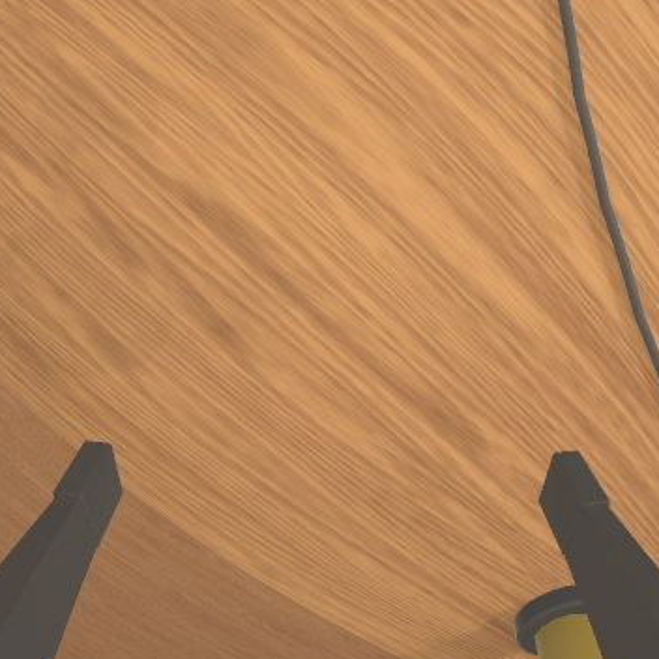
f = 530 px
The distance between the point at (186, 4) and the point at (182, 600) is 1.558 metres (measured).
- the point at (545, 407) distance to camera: 0.278 metres
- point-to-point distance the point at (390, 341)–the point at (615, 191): 0.138 metres
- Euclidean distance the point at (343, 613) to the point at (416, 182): 0.323 metres
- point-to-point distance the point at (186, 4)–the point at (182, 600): 1.558 metres
